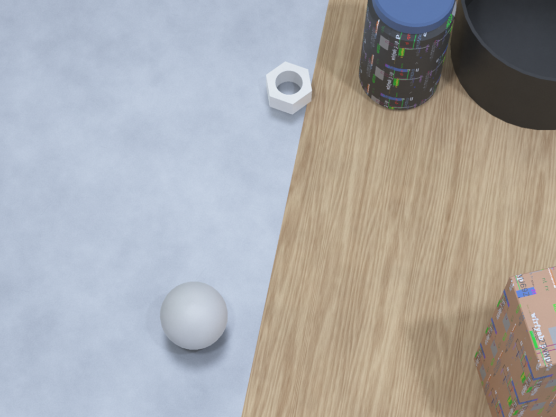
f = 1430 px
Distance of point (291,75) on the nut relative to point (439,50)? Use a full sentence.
A straight line from point (291,75) on the nut to point (439,50) would be 152 millimeters long.

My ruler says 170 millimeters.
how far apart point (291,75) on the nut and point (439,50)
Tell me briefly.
Straight-line distance, point (291,75) on the nut to point (439,50): 170 millimeters.

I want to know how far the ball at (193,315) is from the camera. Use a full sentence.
The depth of the ball at (193,315) is 1302 millimeters.

